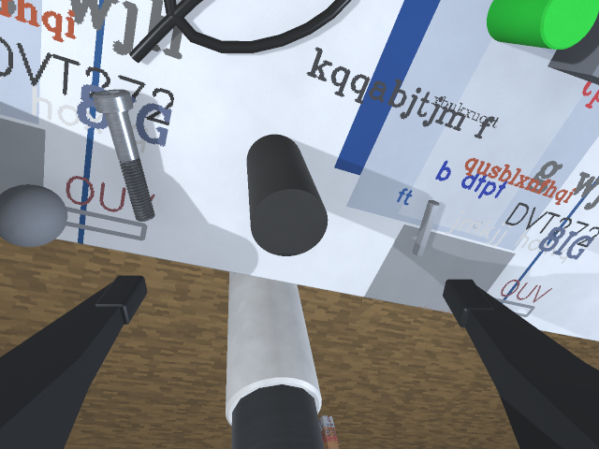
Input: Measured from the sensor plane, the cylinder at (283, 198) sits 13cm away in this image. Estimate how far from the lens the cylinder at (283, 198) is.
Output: 13cm.
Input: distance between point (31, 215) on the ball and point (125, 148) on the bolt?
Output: 4.9cm.
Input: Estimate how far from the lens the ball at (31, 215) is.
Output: 16cm.
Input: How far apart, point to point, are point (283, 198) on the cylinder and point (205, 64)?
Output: 7.9cm.
